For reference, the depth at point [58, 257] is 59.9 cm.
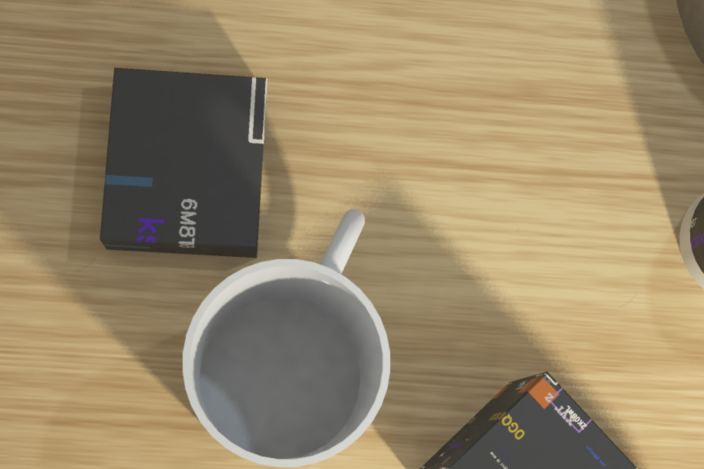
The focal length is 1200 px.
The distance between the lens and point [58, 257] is 59.9 cm.
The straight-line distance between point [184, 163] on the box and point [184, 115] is 2.4 cm.
